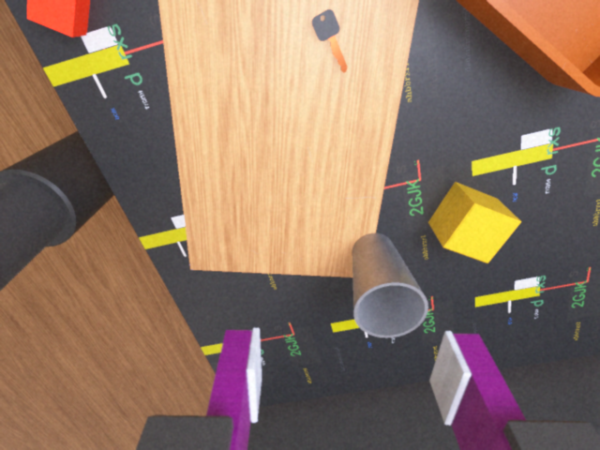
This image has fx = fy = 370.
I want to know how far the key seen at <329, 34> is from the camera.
306mm
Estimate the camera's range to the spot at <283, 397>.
555mm
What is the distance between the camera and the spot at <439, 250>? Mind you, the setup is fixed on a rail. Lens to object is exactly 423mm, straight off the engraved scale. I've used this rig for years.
423mm
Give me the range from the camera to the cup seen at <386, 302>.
384mm
